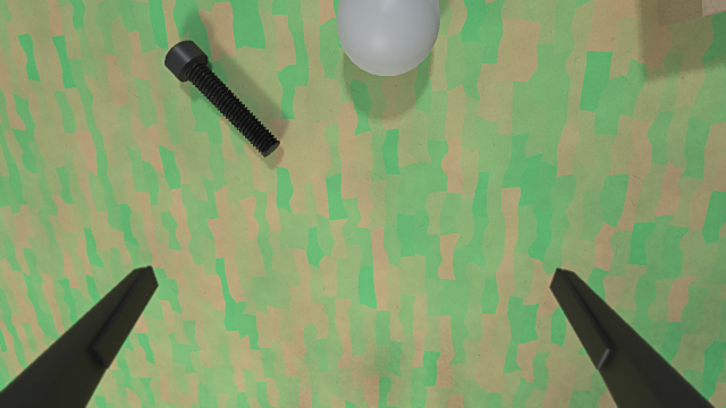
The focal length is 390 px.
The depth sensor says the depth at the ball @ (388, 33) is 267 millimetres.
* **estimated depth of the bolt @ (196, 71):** 354 millimetres
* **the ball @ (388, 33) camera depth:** 267 millimetres
